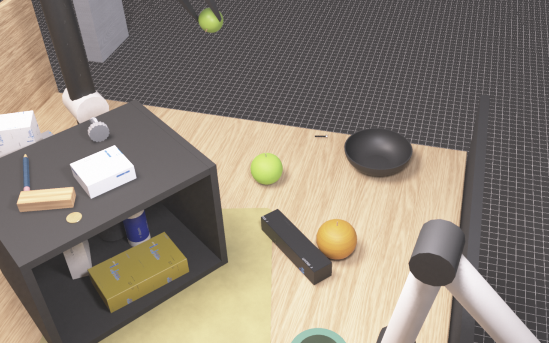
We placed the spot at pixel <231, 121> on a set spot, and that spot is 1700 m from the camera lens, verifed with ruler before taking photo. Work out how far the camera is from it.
About 1700 mm, going by the photo. Is 1700 m a typo?

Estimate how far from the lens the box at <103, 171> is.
Approximately 1088 mm.

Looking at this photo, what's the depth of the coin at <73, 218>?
The coin at <73, 218> sits about 1042 mm away.

